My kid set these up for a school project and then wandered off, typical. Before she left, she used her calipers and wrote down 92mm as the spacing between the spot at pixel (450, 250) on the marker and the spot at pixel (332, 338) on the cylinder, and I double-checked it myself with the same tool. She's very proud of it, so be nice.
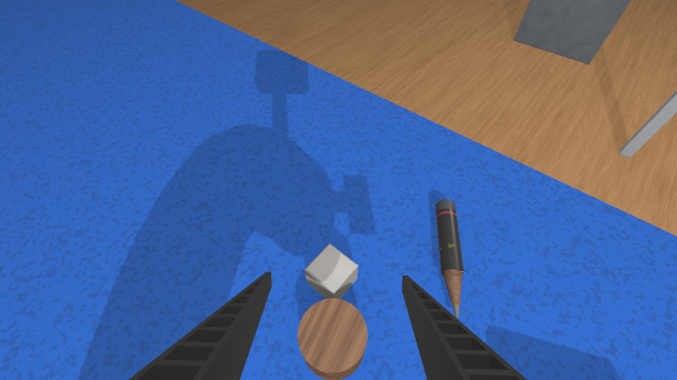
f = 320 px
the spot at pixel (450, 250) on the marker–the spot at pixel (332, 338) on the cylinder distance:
92mm
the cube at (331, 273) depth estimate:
184mm
